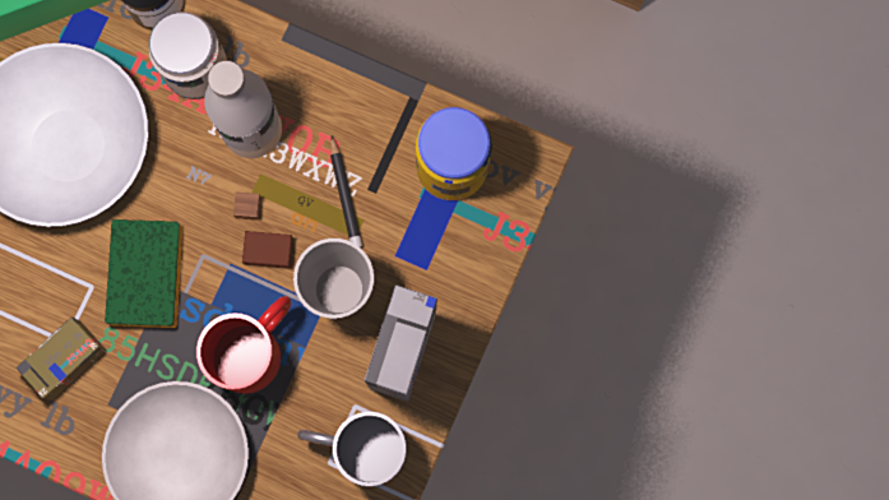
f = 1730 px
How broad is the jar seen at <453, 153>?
0.2 feet

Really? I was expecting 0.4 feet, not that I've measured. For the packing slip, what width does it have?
0.2 feet

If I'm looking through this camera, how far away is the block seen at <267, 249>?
5.5 feet

